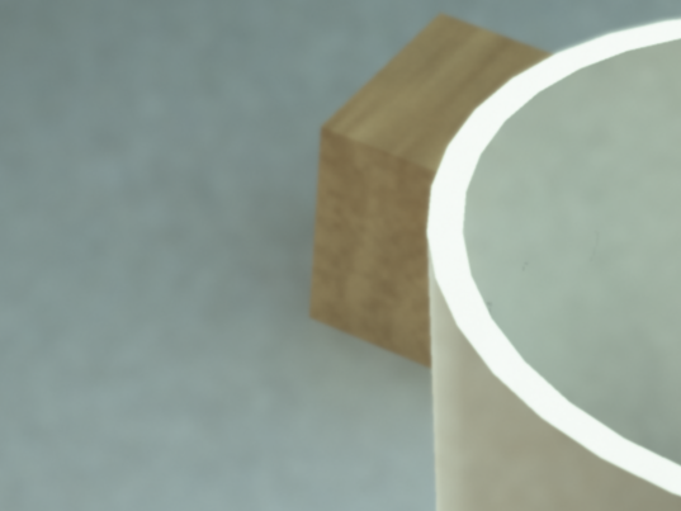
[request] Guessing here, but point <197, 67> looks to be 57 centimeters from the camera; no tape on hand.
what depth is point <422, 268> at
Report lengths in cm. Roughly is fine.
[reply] It's 39 centimeters away.
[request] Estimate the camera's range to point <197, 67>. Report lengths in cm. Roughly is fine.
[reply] 45 centimeters or so.
